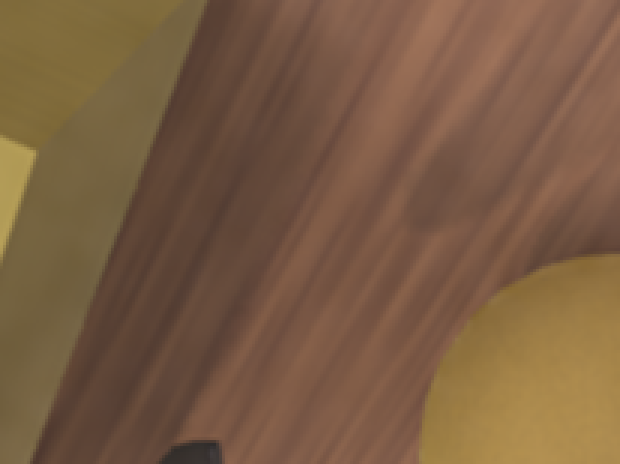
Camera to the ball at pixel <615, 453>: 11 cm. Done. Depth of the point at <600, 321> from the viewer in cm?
11.7
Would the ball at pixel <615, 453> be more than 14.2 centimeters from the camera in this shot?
No
